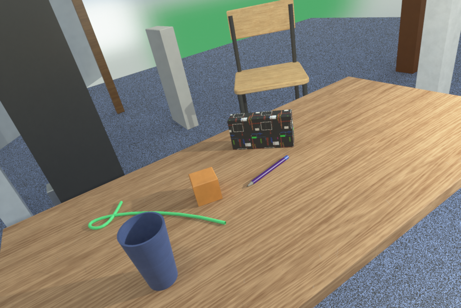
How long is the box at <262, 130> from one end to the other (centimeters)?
16.2 centimeters

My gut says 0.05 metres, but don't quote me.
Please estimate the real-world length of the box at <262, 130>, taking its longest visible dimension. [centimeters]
16.2 centimeters

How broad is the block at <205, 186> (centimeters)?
5.4 centimeters

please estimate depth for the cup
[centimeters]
42.3 centimeters

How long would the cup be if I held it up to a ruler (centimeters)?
12.2 centimeters

